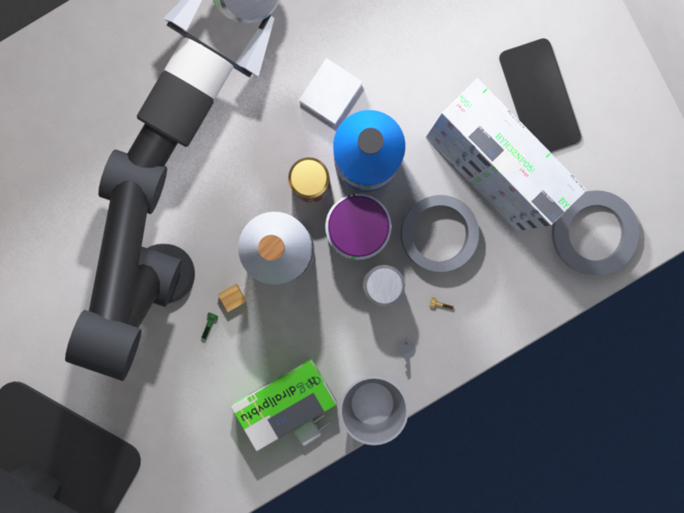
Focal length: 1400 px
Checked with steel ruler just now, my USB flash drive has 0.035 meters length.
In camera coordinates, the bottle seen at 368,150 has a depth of 1.62 meters.
